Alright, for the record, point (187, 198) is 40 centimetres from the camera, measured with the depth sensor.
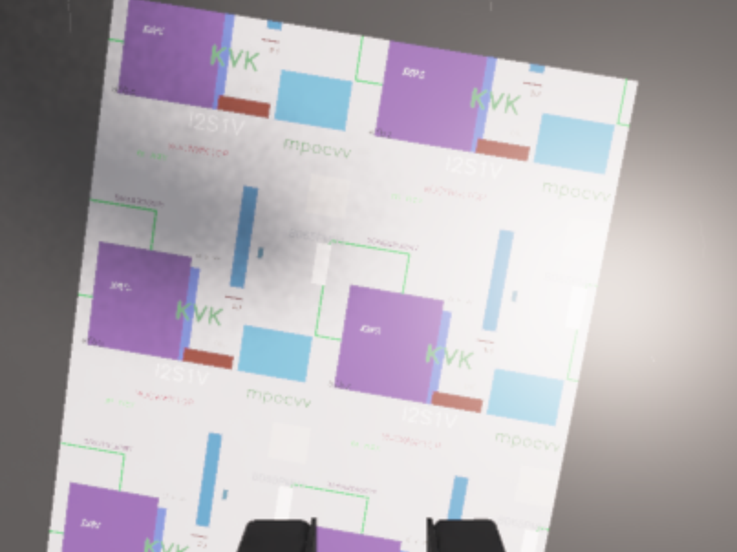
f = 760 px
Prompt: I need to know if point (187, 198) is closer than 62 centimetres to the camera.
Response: Yes

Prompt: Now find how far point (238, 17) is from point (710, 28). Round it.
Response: Around 24 centimetres

